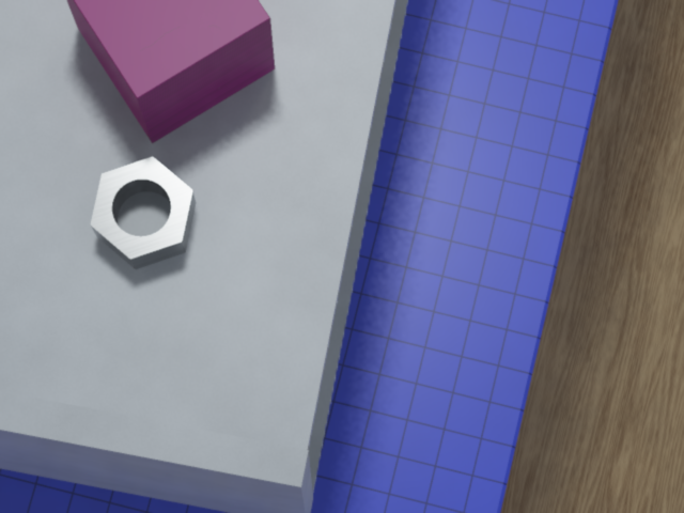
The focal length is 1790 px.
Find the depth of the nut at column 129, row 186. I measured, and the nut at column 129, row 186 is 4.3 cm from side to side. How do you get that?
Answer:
Physical size = 4.3 cm (from the question)
Edges: (93, 230), (194, 196)
Size in pixels = sqrt((194 - 93)^2 + (230 - 196)^2) = 107 px
Distance from the camera = focal length * physical size / size in pixels = 1790 * 4.3 / 107 = 71.9 cm
